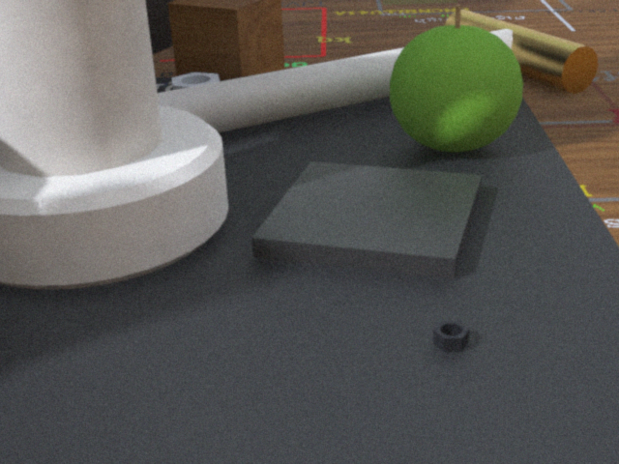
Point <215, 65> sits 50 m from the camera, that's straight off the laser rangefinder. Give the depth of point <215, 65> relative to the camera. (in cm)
50 m can't be right. It looks like about 50.4 centimetres.
